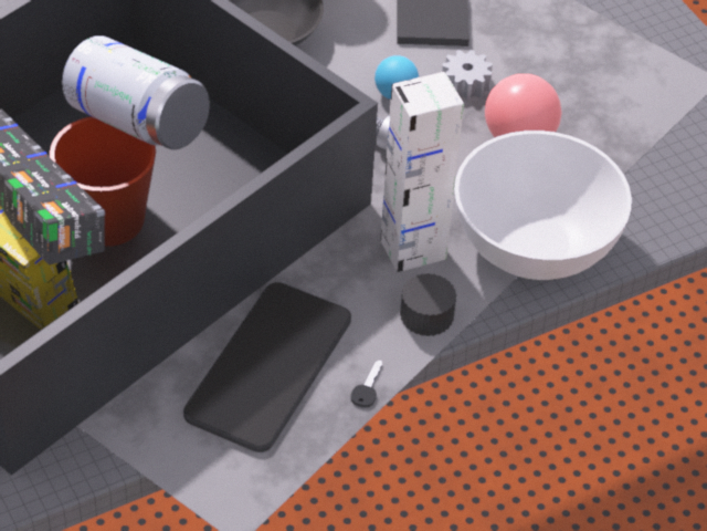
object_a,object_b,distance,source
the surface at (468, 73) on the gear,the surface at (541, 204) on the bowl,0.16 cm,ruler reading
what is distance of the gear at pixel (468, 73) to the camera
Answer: 1.8 m
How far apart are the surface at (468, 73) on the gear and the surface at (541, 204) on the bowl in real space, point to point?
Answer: 0.16 cm can't be right. It looks like about 0.16 m.
